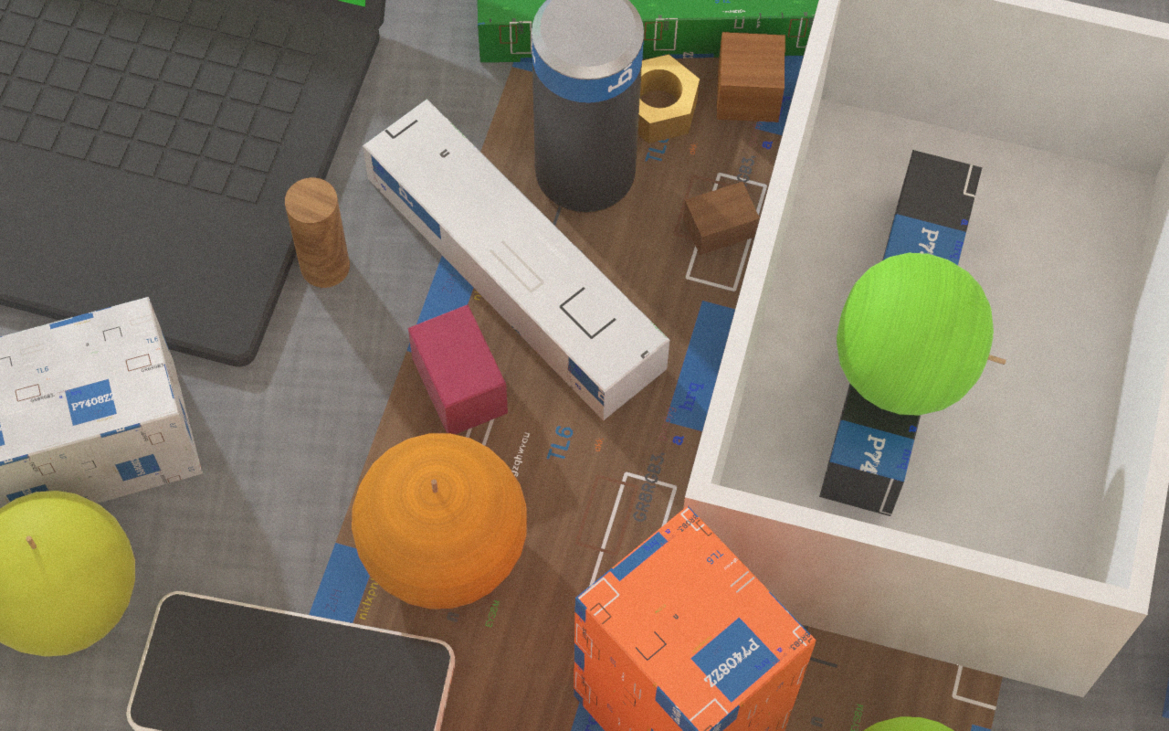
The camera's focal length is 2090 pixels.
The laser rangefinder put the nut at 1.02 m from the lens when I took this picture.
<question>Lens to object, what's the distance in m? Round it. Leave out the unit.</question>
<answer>1.02</answer>
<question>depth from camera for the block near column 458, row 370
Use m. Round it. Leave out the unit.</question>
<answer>0.93</answer>
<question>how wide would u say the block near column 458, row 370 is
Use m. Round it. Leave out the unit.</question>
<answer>0.03</answer>
